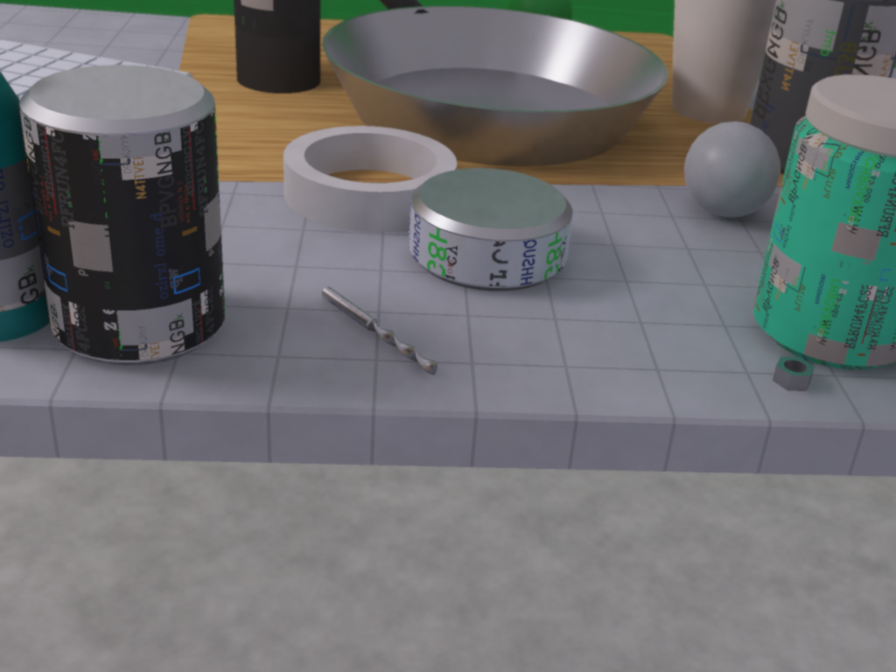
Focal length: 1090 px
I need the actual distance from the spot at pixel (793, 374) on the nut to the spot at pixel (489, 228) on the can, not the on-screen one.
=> Around 6.3 inches, point to point.
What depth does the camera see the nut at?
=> Around 19.5 inches.
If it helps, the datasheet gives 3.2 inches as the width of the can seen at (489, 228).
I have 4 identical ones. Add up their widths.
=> It works out to 12.8 inches.
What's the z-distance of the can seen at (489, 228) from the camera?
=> 20.9 inches.
